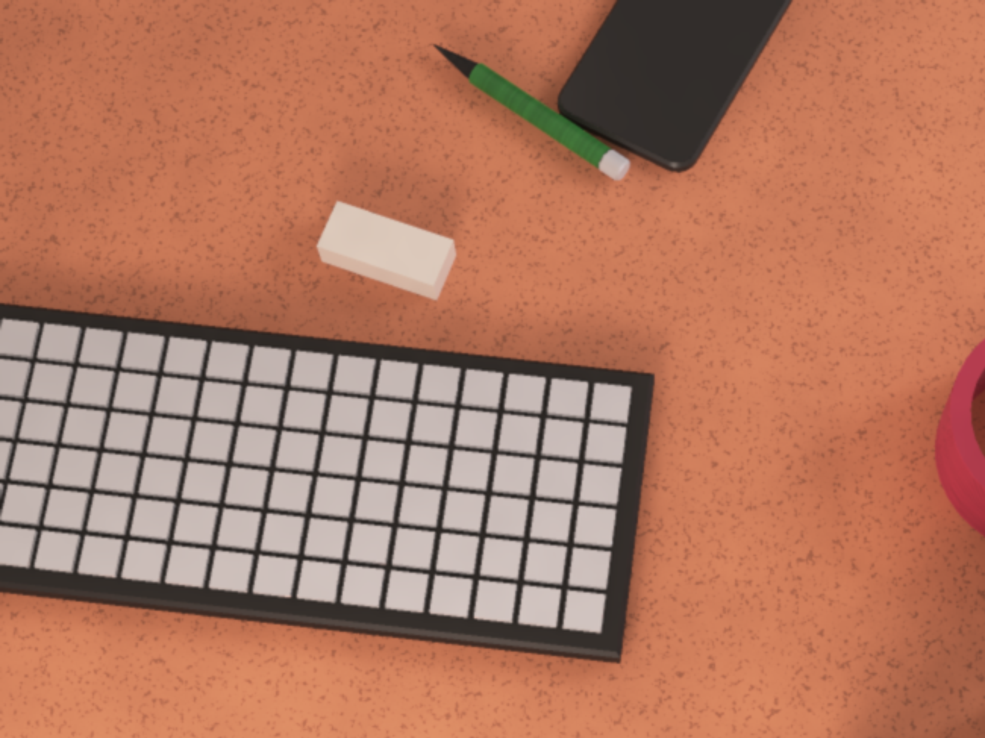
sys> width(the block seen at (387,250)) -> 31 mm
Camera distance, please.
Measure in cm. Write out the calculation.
Actual size ~ 3.1 cm, as given
Edges: (376, 280), (395, 222)
Size in pixels = sqrt((395 - 376)**2 + (280 - 222)**2) = 61 px
Focal length ~ 2100 px
Depth = focal length * actual size / size in pixels = 2100 * 3.1 / 61 = 106.7 cm
